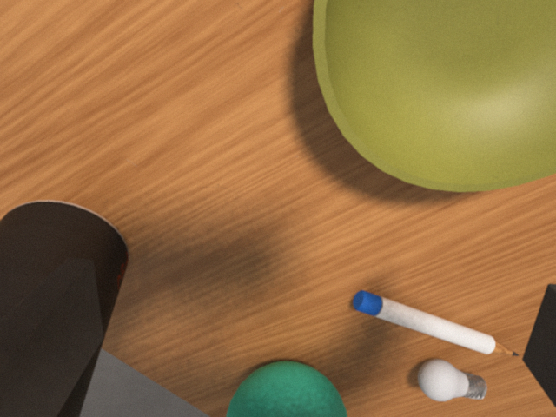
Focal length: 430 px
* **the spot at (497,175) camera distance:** 14.1 cm
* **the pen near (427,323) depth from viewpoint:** 22.2 cm
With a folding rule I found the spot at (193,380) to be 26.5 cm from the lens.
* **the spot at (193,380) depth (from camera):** 26.5 cm
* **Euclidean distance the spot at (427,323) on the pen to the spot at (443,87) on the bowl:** 12.7 cm
